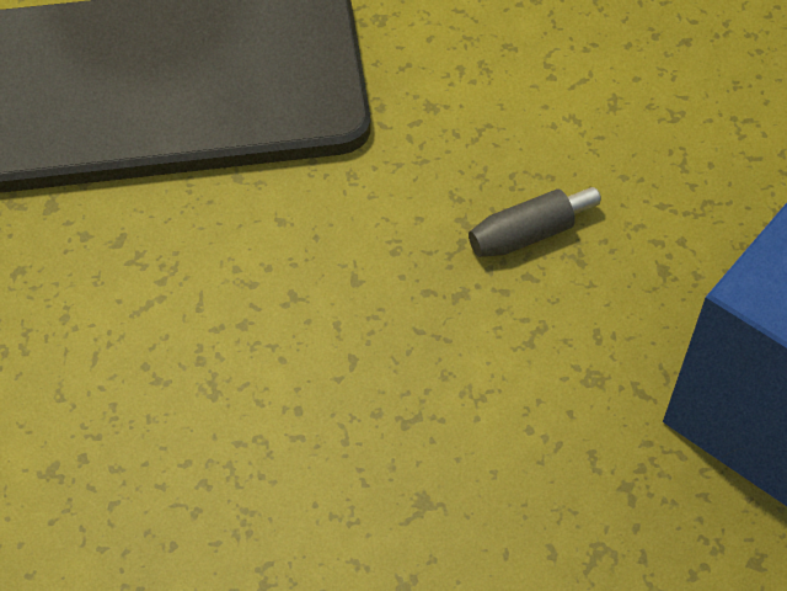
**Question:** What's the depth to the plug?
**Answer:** Around 34.6 cm

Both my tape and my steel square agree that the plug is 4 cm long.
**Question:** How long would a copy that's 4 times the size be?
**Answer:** 16 cm

